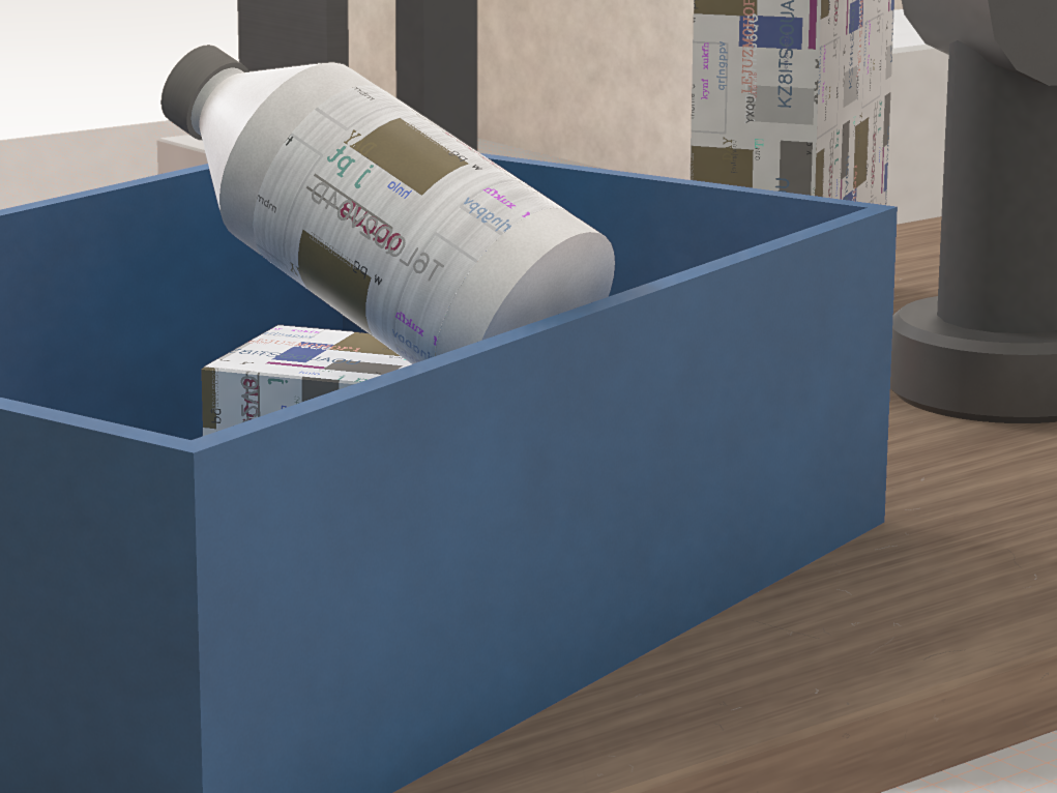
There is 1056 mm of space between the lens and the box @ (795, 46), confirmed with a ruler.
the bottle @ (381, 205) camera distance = 732 mm.
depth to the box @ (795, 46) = 1056 mm.
